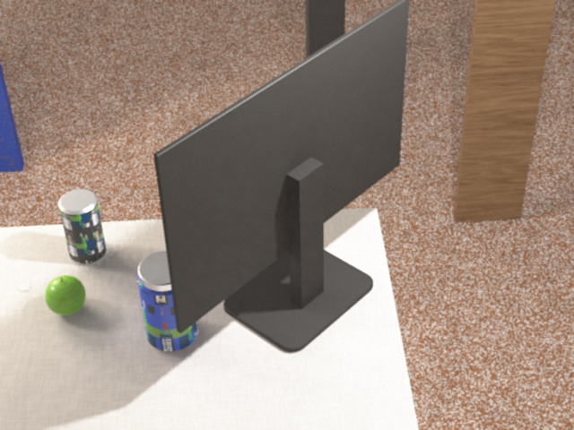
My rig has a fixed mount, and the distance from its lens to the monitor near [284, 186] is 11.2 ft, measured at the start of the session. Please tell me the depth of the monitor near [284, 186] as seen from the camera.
11.2 ft.

